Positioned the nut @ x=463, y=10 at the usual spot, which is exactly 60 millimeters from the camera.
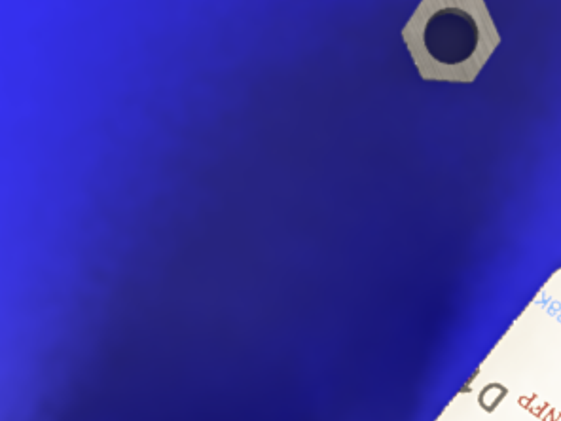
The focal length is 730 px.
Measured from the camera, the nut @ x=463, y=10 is 60 millimeters away.
